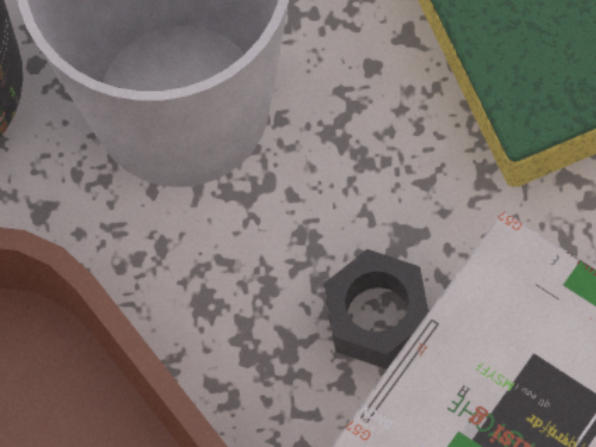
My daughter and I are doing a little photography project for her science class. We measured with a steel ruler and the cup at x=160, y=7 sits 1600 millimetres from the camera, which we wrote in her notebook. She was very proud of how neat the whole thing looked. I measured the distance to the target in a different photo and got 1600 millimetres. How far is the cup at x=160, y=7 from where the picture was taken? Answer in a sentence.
The depth is 1600 millimetres.
